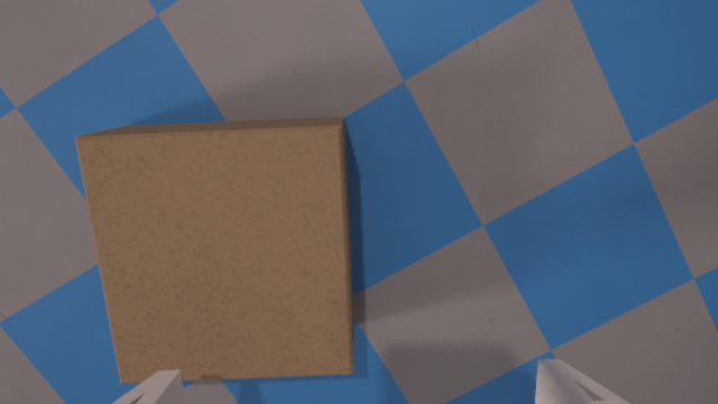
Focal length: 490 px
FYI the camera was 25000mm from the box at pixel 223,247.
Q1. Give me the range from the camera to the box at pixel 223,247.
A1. It looks closer to 111mm, so I'd double-check that 25000mm.

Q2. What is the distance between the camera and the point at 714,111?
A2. 129mm

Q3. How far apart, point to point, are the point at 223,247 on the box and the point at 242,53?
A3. 50mm

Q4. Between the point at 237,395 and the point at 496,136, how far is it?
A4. 108mm

